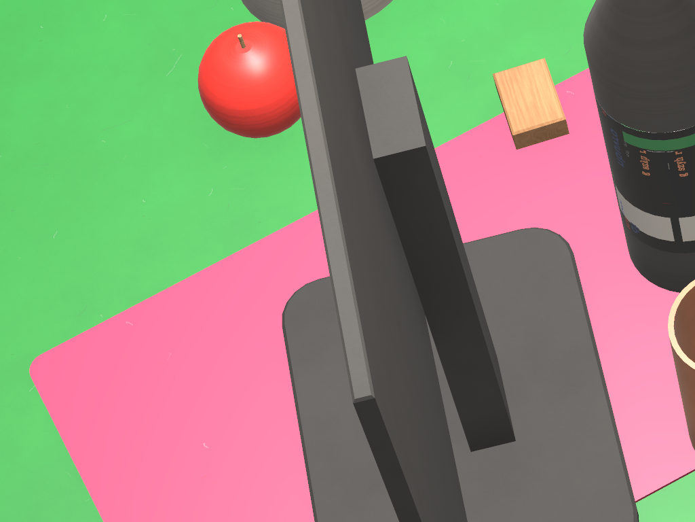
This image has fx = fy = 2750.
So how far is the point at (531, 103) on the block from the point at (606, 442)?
0.8 ft
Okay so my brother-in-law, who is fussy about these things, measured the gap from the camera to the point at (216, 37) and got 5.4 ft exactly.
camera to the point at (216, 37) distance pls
5.4 ft
